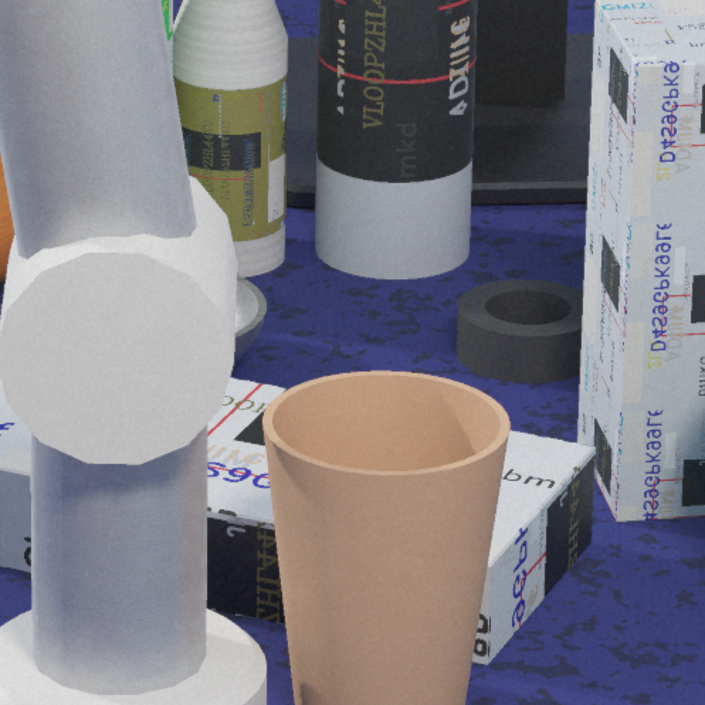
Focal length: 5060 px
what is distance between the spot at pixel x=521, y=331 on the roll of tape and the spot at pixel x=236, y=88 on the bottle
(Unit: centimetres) Roughly 15 centimeters
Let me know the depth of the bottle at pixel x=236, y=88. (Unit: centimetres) Roughly 190 centimeters
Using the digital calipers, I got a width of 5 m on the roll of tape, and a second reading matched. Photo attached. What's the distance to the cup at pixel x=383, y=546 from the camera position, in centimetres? Roughly 156 centimeters
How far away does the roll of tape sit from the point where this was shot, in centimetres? Roughly 185 centimeters
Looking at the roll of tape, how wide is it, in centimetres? 5 m can't be right. It looks like about 5 centimeters.
